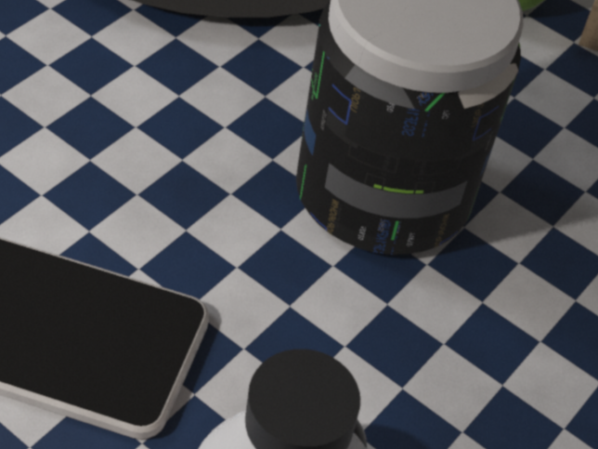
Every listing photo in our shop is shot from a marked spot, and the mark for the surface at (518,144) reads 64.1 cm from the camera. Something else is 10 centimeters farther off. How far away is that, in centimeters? 74.1 centimeters
